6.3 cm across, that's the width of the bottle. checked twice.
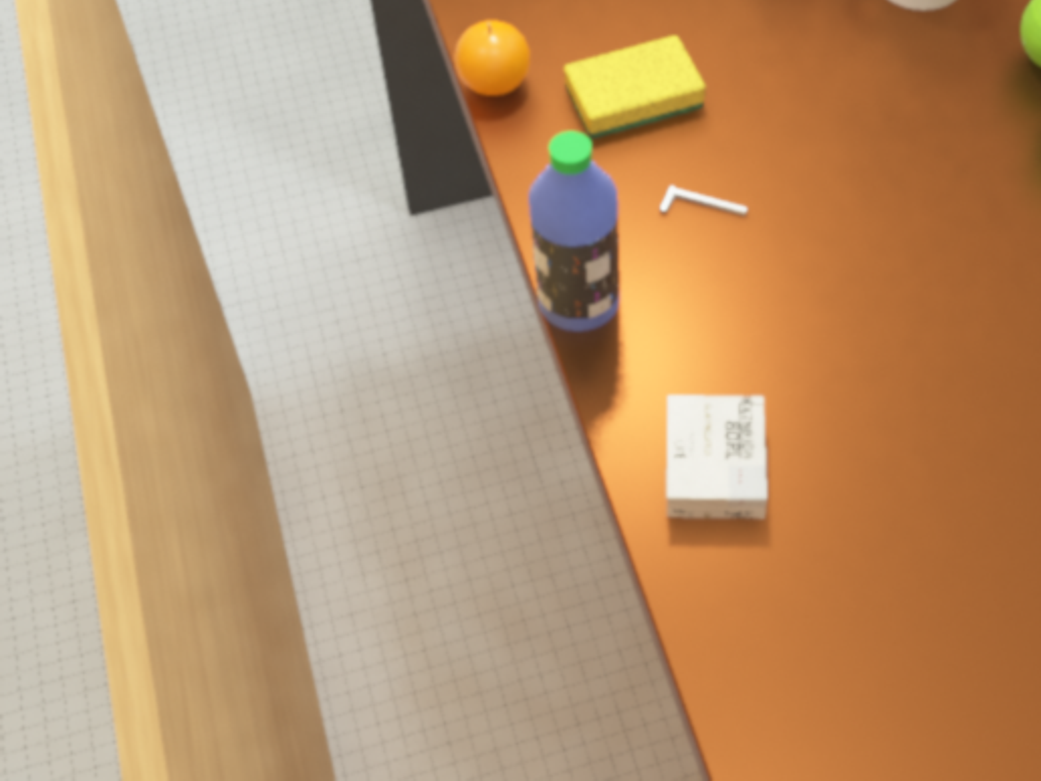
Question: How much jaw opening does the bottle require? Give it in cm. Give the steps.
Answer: Real size = 6.3 cm, as given
So the width is 6.3 cm.
